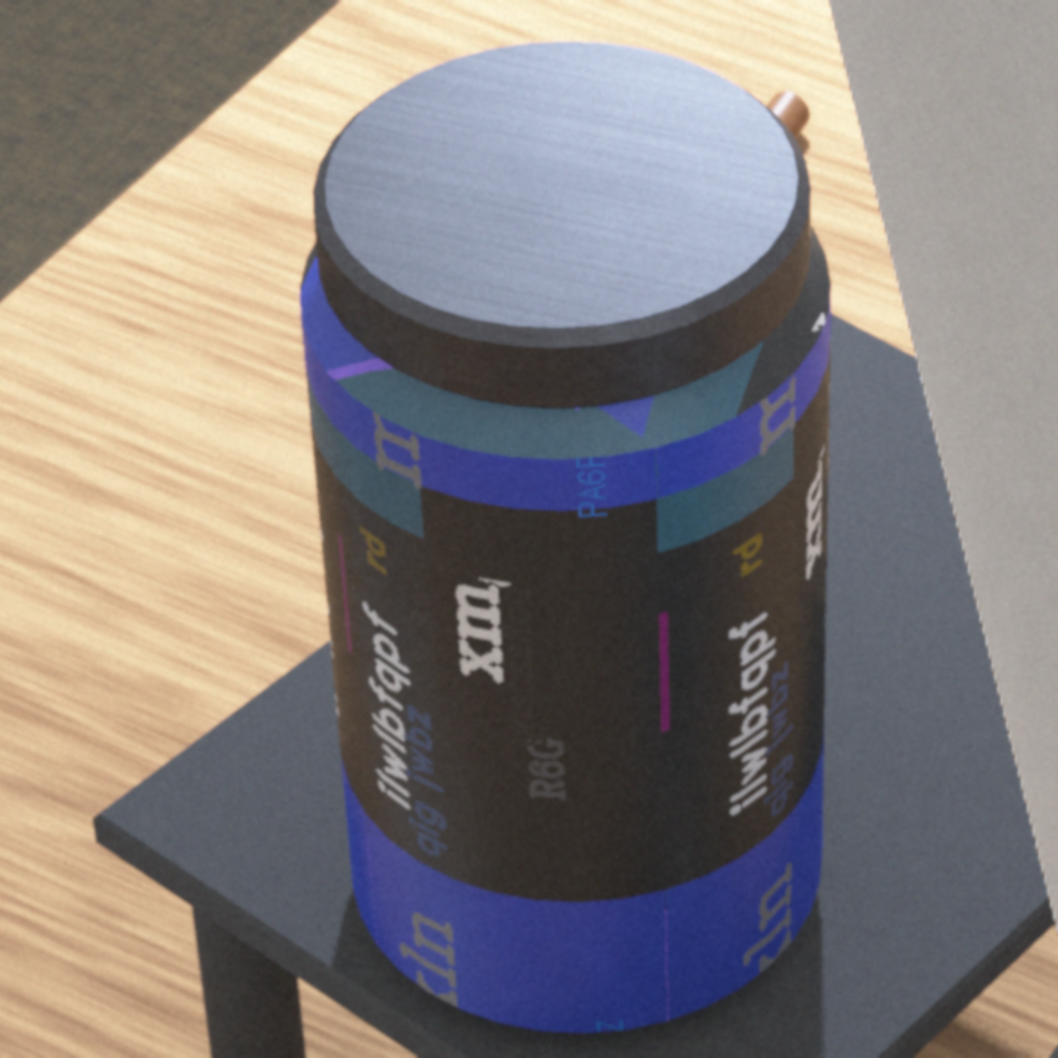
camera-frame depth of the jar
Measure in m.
0.615 metres
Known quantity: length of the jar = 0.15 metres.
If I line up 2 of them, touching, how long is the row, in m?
0.3 metres
